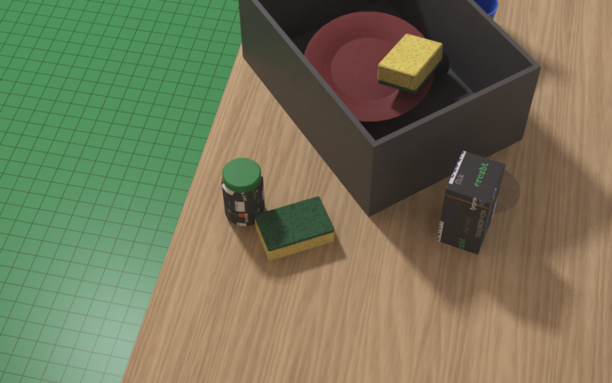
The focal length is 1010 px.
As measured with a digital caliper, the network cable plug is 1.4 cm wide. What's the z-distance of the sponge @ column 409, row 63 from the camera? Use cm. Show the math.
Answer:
True span: about 7.4 cm
Edges: (392, 48), (428, 78)
Span in the image = sqrt((428 - 392)^2 + (78 - 48)^2) = 47 px
Depth = focal length * true span / span in the image = 1010 * 7.4 / 47 = 159.0 cm
